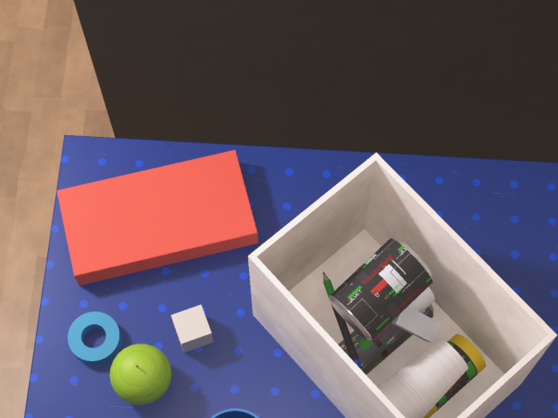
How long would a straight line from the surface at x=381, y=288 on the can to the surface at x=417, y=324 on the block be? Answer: 0.09 metres
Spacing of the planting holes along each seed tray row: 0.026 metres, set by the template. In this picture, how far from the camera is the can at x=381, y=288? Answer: 1.37 metres
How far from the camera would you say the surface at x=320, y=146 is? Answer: 2.1 metres
